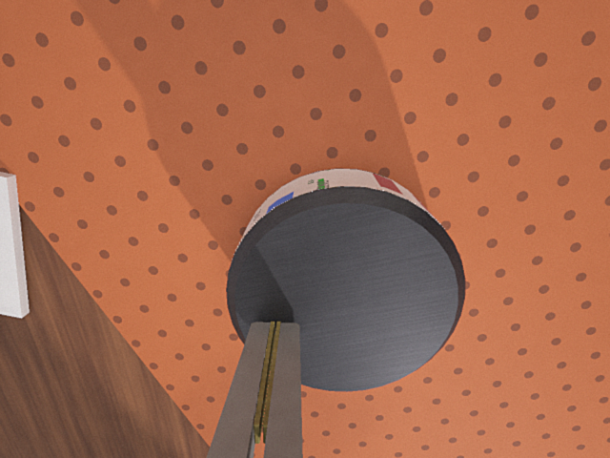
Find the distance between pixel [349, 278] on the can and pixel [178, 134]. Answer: 8.5 cm
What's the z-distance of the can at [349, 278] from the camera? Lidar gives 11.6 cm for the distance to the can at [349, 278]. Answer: 11.6 cm
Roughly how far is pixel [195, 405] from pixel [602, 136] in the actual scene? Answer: 22.3 cm
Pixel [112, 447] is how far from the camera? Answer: 20.6 cm
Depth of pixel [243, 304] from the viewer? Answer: 12.1 cm
